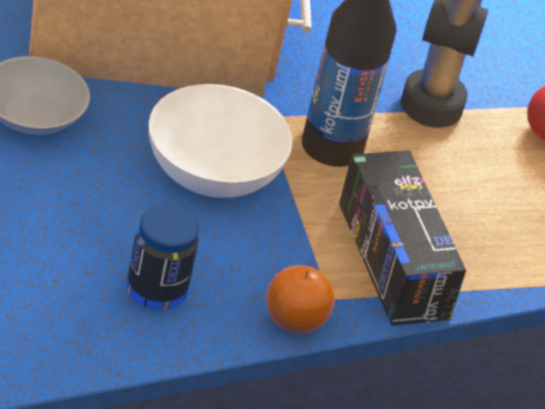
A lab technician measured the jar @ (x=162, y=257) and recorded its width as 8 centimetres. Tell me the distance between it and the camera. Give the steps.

Real span = 8.0 cm, as given
Edges: (133, 251), (193, 263)
Apparent span = √((193 − 133)² + (263 − 251)²) = 61 px
Focal length ≈ 2290 px
Distance = focal length × real span / apparent span = 2290 × 8.0 / 61 = 300.3 cm
